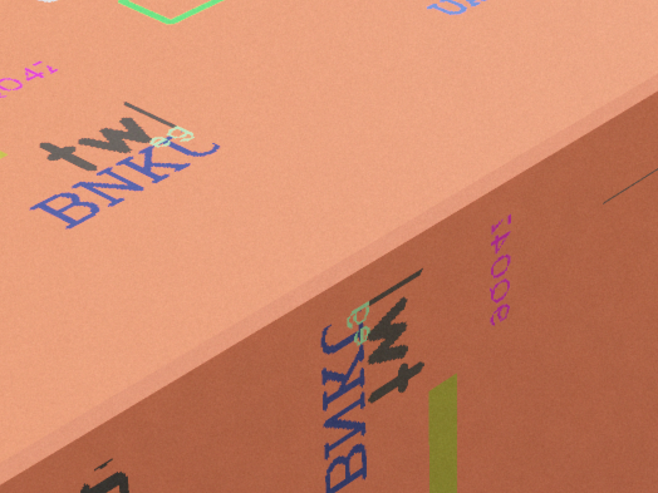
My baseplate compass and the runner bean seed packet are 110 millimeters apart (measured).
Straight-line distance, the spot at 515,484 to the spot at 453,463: 9 millimeters.
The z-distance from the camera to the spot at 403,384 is 182 millimeters.
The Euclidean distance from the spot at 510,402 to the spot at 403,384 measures 14 millimeters.
